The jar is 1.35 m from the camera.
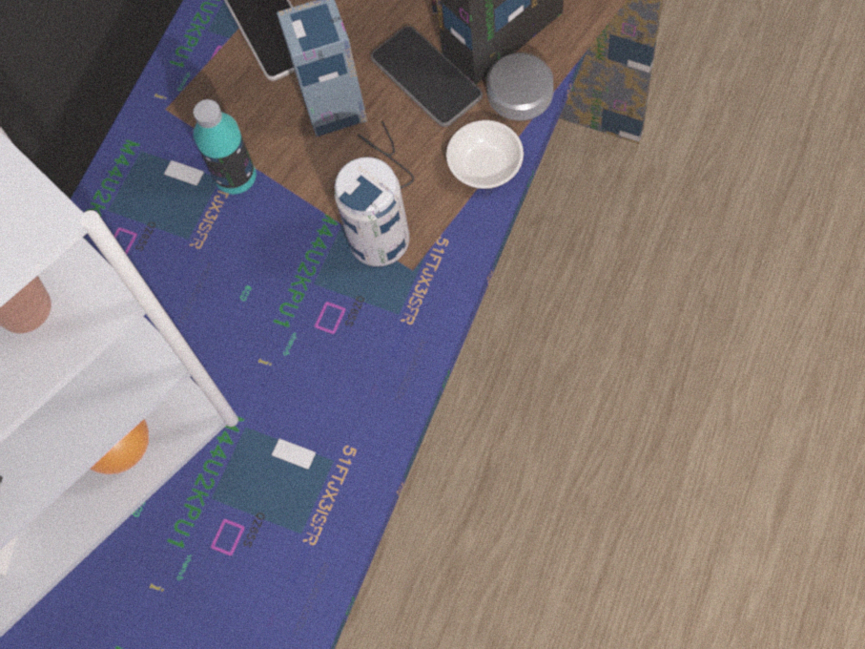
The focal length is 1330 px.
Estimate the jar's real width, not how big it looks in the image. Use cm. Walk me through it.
Depth ≈ 135.0 cm (your figure)
Edge pixels: (342, 220), (402, 203)
Span in the image = √((402 − 342)² + (220 − 203)²) = 62 px
Real span = depth × span in the image / focal length = 135.0 × 62 / 1330 = 6.3 cm
